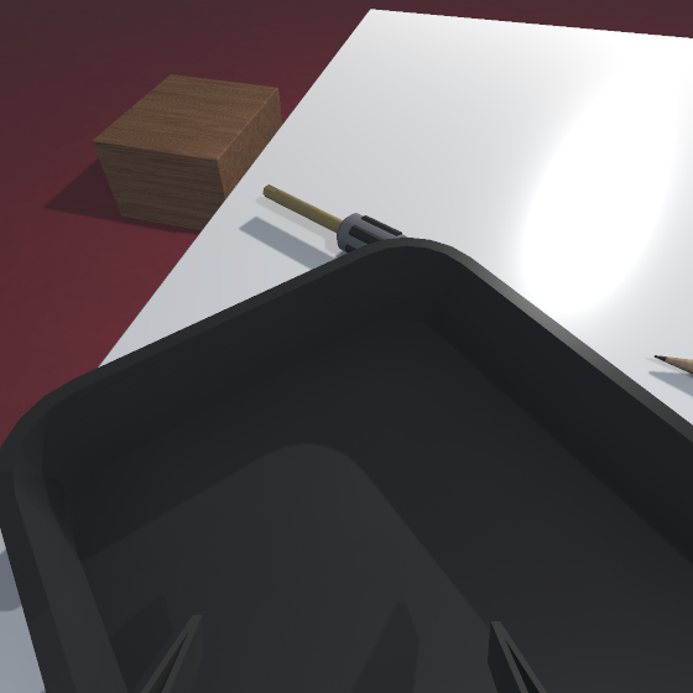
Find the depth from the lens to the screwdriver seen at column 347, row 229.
304mm

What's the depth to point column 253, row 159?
1866mm

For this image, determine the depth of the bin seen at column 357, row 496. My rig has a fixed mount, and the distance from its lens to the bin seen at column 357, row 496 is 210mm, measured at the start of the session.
210mm

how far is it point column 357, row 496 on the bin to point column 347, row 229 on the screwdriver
149mm

